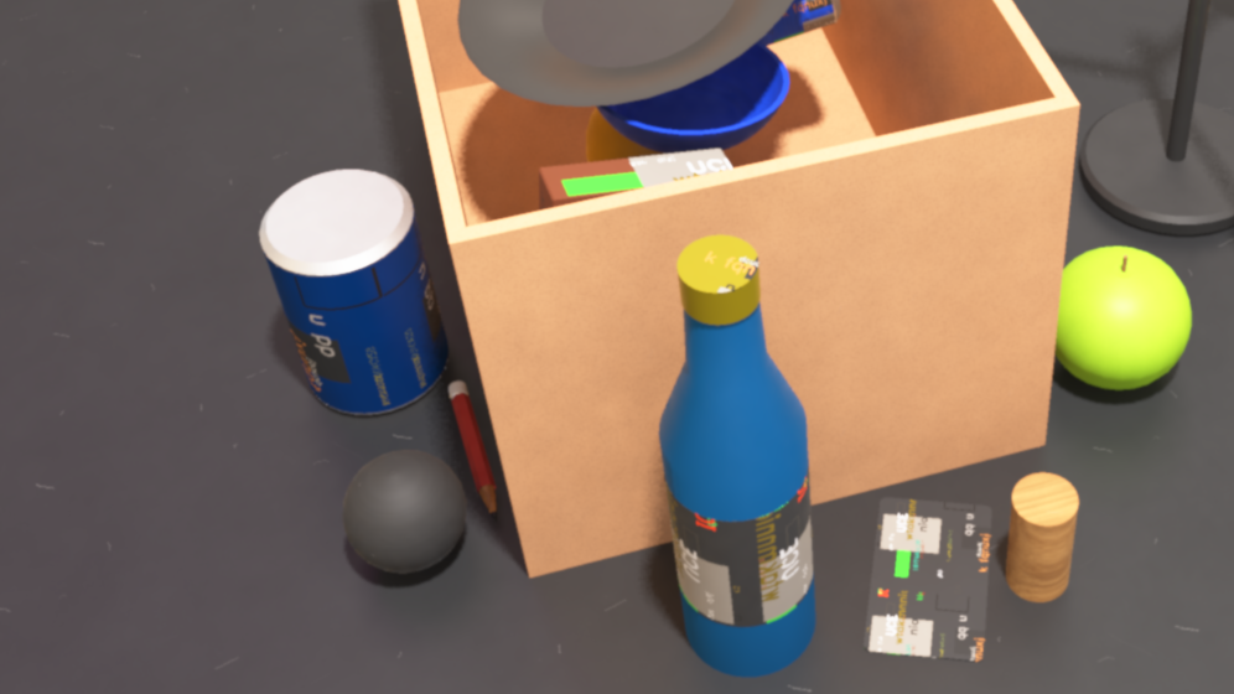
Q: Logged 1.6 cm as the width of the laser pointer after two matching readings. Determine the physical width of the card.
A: 5.3 cm
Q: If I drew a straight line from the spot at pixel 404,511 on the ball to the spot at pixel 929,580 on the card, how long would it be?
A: 24.3 cm
